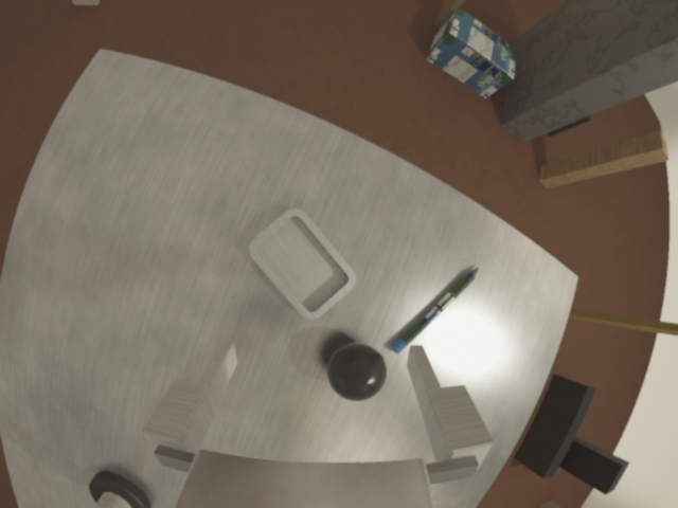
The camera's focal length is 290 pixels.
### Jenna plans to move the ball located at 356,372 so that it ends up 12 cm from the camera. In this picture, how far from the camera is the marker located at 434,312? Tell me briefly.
Estimated at 30 cm.

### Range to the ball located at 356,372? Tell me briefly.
Around 23.6 cm.

